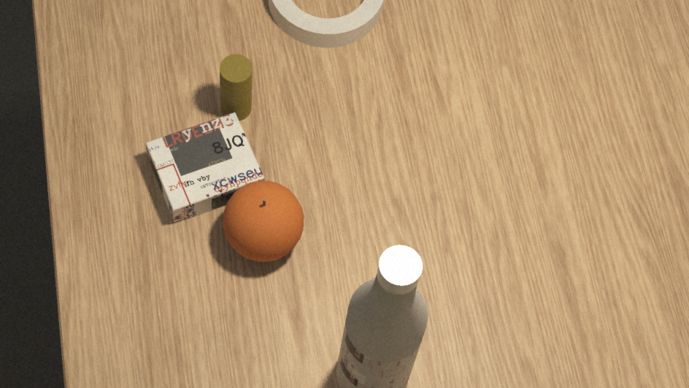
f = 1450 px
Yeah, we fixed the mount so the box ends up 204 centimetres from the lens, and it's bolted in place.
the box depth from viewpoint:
204 centimetres
